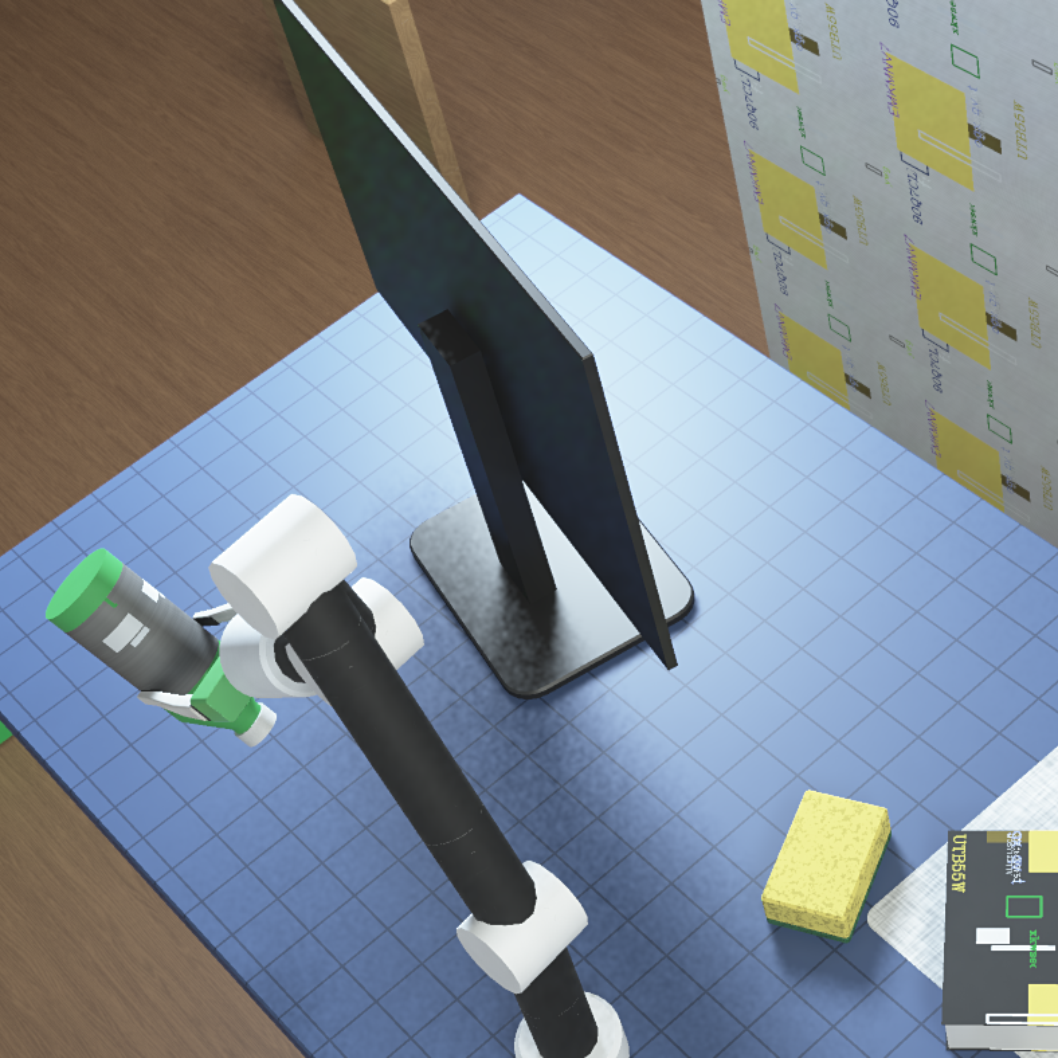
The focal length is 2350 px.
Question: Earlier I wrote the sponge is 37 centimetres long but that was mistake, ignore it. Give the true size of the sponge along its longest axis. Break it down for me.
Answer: Depth ≈ 164.2 cm
Edge pixels: (801, 931), (851, 801)
Apparent size = √((851 − 801)² + (931 − 801)²) = 139 px
Physical size = depth × apparent size / focal length = 164.2 × 139 / 2350 = 9.7 cm
